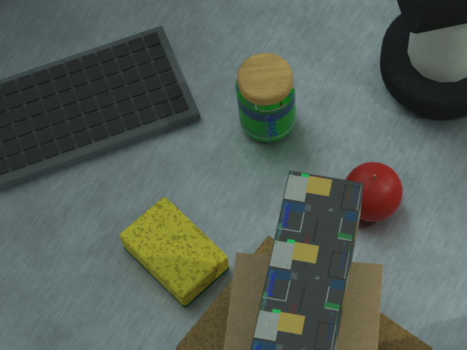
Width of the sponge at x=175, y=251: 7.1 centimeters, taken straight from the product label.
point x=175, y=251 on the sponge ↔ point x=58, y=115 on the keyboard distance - 23.1 centimeters
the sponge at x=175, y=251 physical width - 7.1 centimeters
